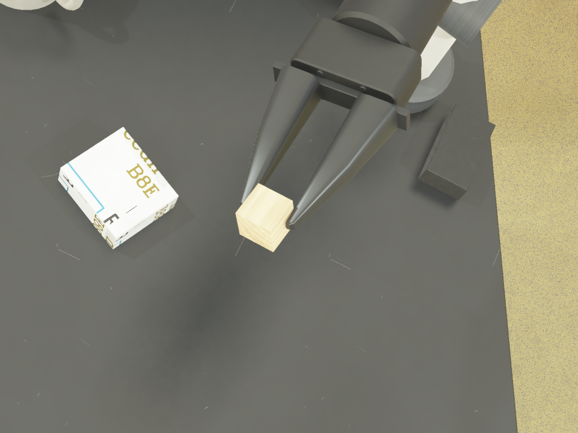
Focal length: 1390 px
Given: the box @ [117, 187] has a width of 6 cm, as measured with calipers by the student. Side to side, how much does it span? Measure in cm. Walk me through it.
True size = 6.0 cm (as stated)
No estimate is needed, so the answer is 6.0 cm.
